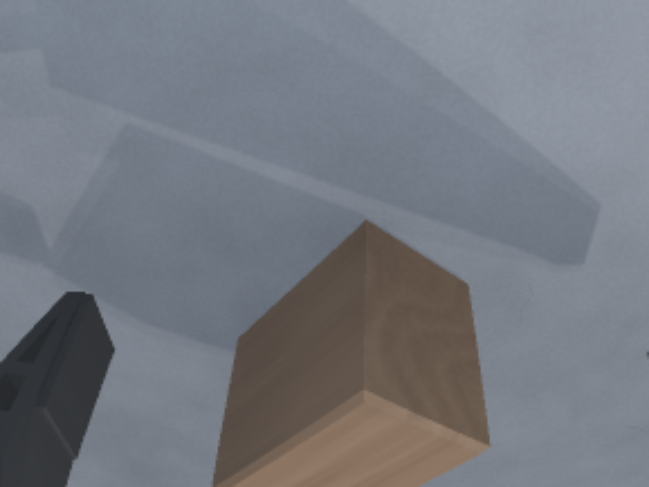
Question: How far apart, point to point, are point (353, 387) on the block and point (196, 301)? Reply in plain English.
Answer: Straight-line distance, point (353, 387) on the block to point (196, 301): 5.8 centimetres.

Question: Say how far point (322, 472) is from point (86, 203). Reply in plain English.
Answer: A string stretched from point (322, 472) to point (86, 203) would measure 6.9 centimetres.

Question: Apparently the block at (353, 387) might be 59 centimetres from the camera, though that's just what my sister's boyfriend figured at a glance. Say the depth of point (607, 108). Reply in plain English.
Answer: The scene depth at point (607, 108) is 10.3 centimetres.

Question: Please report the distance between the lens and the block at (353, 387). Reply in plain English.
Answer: The block at (353, 387) sits 9.5 centimetres from the camera.

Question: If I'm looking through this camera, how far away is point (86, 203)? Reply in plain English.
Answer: The z-distance from the camera to point (86, 203) is 12.5 centimetres.

